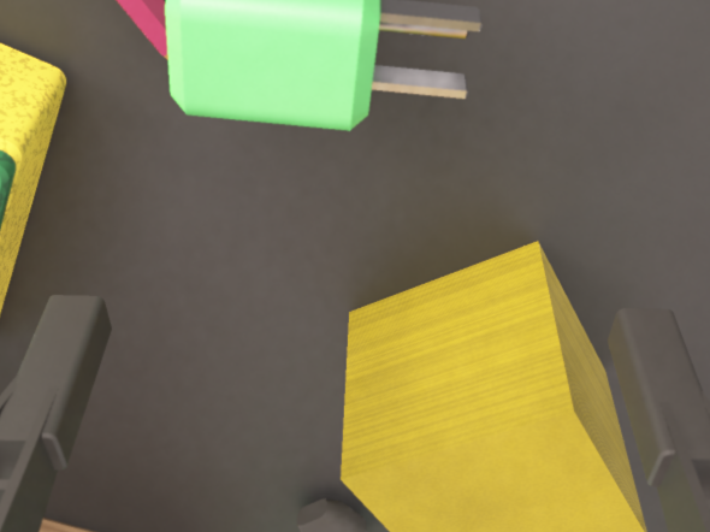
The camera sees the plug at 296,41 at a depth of 13 centimeters.
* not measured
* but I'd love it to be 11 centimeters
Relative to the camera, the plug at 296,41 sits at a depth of 13 centimeters.
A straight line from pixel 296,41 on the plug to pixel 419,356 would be 9 centimeters long.
